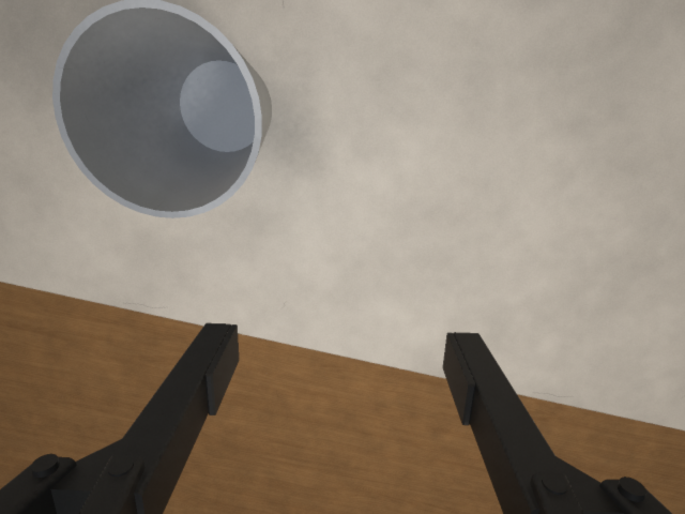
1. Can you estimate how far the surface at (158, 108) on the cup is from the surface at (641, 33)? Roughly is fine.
29 cm
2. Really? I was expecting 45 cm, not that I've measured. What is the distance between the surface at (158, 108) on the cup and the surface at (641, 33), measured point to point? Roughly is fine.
29 cm
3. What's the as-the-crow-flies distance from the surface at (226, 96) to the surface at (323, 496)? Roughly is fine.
135 cm
